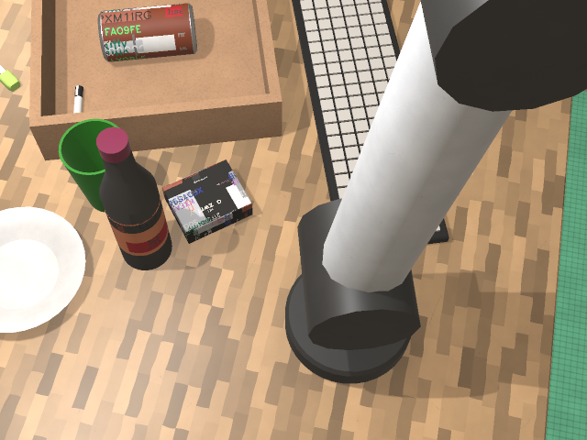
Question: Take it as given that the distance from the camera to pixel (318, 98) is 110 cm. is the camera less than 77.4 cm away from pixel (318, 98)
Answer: No

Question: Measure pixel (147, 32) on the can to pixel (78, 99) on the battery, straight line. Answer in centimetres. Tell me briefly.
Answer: It comes to 12.6 cm.

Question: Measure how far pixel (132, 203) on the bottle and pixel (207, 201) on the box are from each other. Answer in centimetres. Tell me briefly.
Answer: Straight line: 15.7 cm.

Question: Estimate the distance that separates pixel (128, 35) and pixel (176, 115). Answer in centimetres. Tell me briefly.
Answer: Straight line: 15.1 cm.

